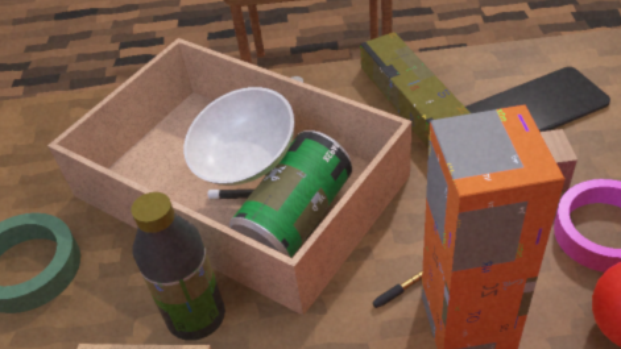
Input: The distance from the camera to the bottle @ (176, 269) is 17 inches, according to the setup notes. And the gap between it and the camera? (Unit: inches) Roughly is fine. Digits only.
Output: 17
